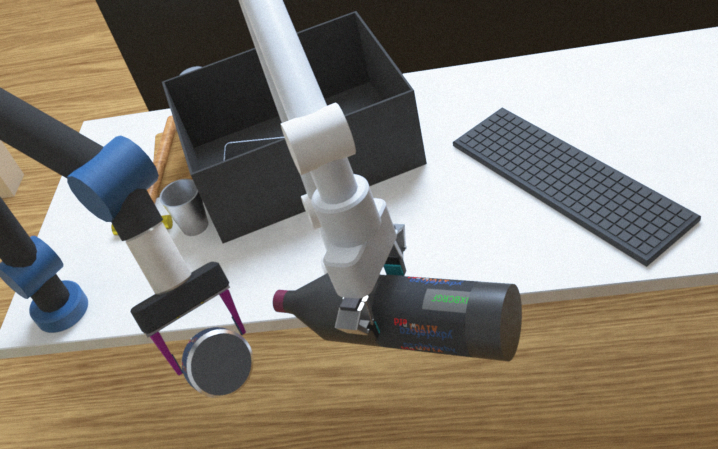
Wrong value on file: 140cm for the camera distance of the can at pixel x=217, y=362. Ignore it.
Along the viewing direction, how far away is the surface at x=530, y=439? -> 187cm
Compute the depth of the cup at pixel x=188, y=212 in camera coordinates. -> 139.7cm
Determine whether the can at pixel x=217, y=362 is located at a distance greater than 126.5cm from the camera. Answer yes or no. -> no
